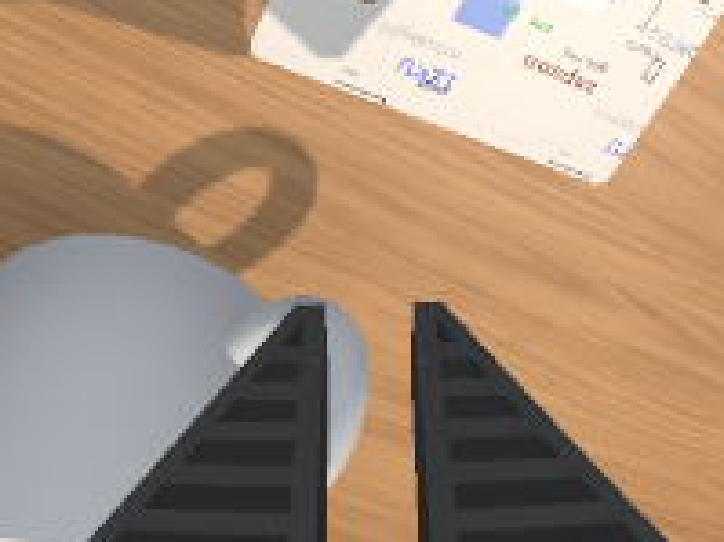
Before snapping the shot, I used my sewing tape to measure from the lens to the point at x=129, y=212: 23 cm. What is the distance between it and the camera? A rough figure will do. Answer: According to the information above, 23 cm.
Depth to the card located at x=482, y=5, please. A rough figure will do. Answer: That's 19 cm.
